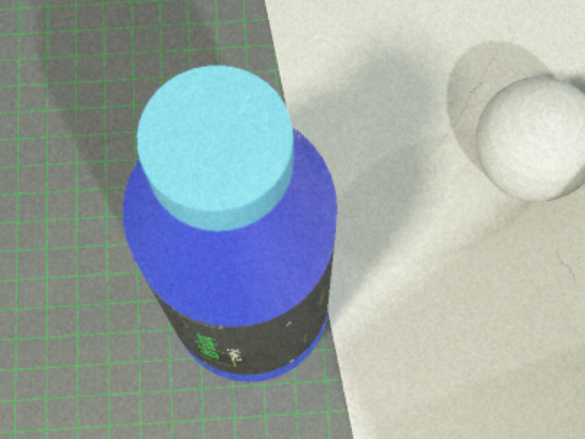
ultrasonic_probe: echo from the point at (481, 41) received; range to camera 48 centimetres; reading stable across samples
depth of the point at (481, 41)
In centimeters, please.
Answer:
The camera is 48 centimetres from the point at (481, 41).
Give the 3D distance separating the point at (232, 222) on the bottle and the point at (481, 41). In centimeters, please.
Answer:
I get 24.5 centimetres.
